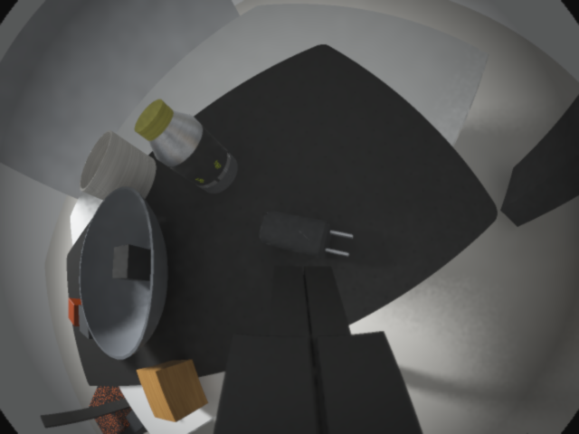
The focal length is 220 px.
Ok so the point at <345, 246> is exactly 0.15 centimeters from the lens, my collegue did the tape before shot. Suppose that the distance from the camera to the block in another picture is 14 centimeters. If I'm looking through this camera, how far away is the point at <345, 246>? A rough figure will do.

I think there's been a mix-up: it looks like 16 centimeters, not 0.15 centimeters.

